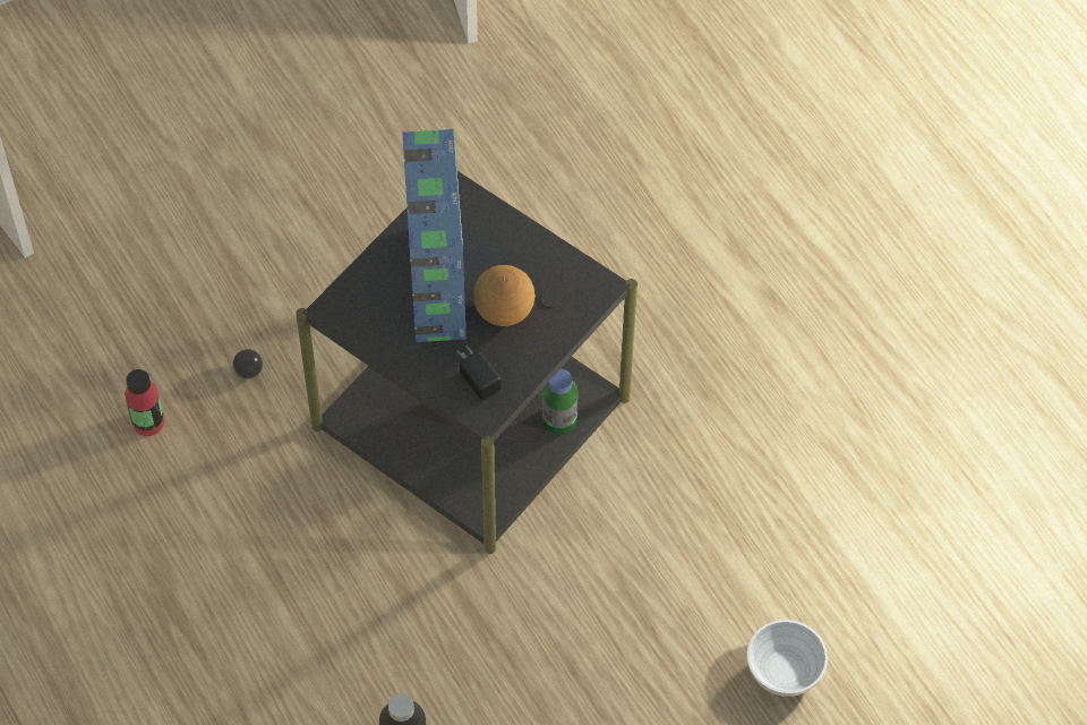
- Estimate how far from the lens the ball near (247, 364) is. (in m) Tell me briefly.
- Somewhere near 3.46 meters.
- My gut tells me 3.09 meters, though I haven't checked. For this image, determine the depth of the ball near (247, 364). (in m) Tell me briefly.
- 3.46 meters from the camera.
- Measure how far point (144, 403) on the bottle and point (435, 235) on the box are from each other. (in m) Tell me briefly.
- Roughly 0.56 meters in a straight line.
